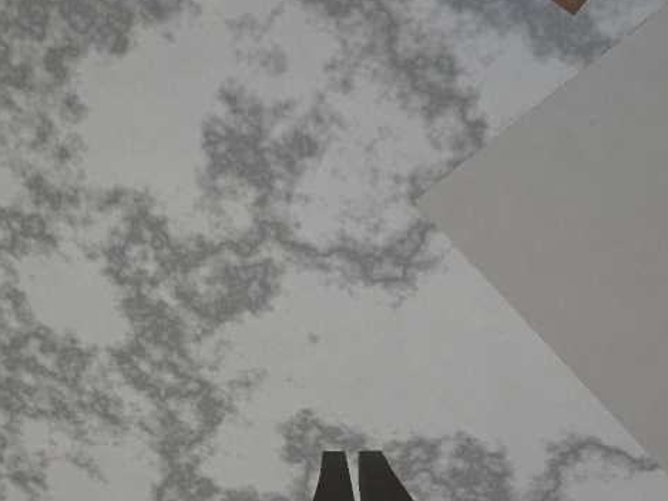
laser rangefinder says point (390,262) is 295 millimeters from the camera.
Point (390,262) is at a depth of 295 millimeters.
